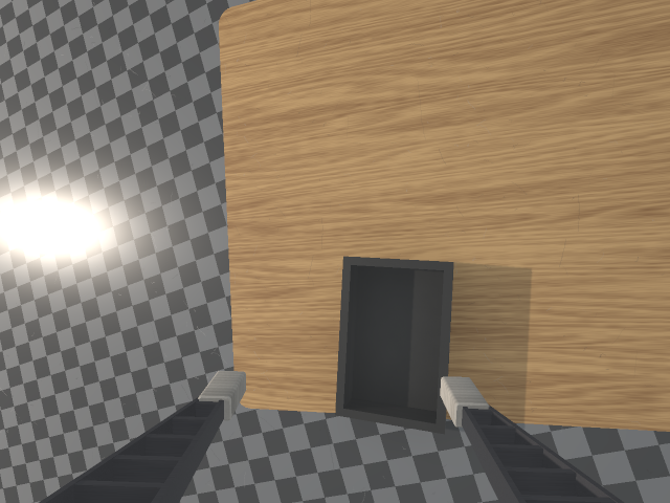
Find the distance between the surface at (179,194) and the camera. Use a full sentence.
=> The depth of the surface at (179,194) is 35.8 cm.
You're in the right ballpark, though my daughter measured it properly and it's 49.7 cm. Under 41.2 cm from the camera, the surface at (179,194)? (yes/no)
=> no
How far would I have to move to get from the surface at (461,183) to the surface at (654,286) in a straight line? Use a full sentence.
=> Going straight from the surface at (461,183) to the surface at (654,286) covers 18.6 cm.
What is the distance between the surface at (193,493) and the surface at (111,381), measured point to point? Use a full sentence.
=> A string stretched from the surface at (193,493) to the surface at (111,381) would measure 17.2 cm.
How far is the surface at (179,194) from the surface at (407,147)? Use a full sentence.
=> In the real scene, the surface at (179,194) and the surface at (407,147) are separated by 27.7 cm, point to point.
